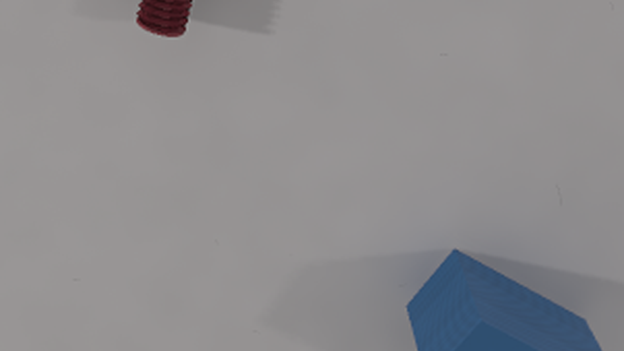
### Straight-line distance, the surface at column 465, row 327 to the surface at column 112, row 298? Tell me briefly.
About 16 cm.

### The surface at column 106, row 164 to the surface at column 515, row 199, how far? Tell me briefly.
About 18 cm apart.

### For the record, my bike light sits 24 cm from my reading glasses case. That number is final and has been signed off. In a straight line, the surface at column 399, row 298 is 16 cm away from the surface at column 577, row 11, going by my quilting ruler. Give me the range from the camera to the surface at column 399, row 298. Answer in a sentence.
The depth is 45 cm.

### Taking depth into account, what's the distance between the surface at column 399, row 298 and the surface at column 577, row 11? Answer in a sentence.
It comes to 16 cm.

